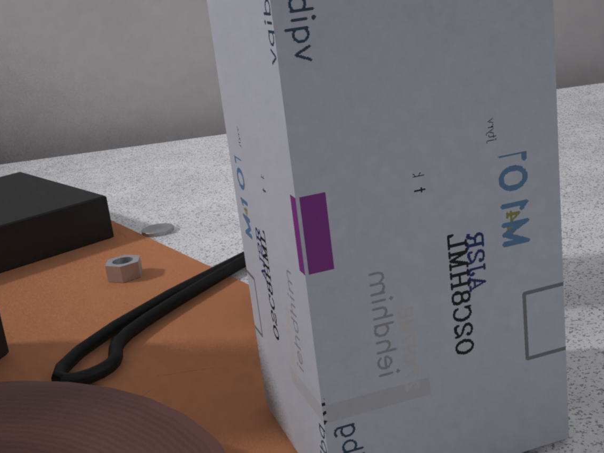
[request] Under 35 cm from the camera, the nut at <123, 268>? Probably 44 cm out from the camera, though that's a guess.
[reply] no
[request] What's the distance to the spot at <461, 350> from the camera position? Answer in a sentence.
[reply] The spot at <461, 350> sits 24 cm from the camera.
